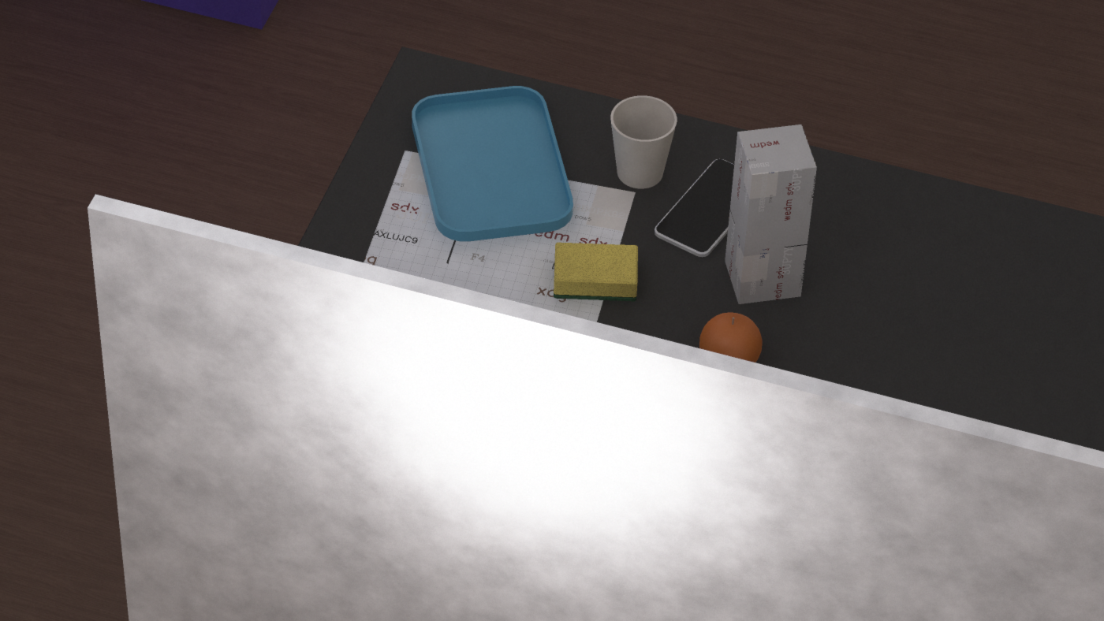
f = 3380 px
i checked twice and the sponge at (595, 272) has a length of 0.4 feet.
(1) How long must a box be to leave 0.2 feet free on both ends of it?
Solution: 0.8 feet.
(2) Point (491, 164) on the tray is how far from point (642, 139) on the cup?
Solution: 0.8 feet.
